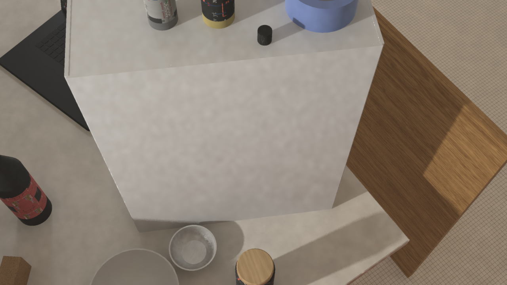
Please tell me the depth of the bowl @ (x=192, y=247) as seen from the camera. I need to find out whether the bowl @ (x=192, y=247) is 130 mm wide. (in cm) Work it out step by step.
True size ≈ 10.2 cm
Opposite edges: (168, 247), (216, 247)
Apparent size = 216 − 168 = 48 px
Focal length ≈ 560 px
Distance from the camera = focal length × true size / apparent size = 560 × 10.2 / 48 = 119.0 cm
